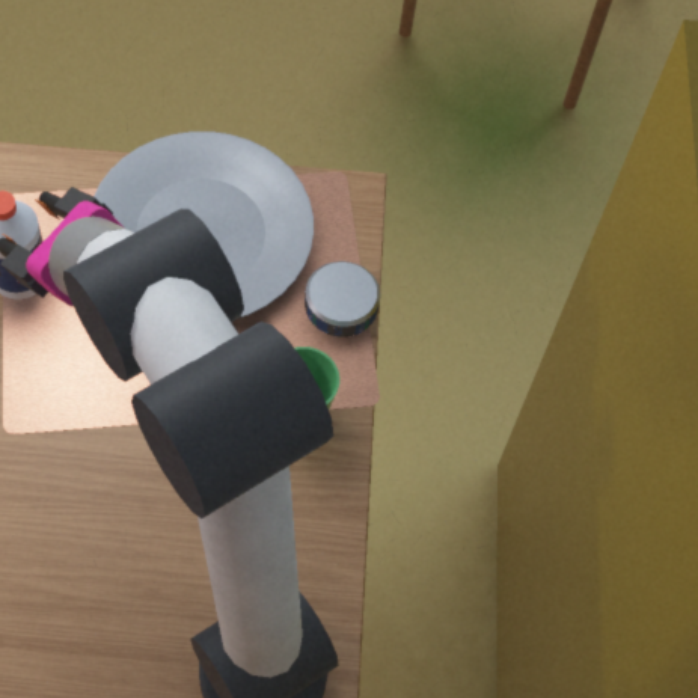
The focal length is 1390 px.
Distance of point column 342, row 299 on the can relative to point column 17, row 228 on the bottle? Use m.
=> ~0.372 m
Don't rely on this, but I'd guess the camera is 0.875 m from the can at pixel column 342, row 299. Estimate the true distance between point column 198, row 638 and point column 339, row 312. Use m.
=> ~0.427 m
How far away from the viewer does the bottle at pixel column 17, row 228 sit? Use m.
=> ~1.485 m
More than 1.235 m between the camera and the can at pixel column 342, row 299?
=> yes
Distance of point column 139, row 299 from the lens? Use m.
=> ~1.013 m
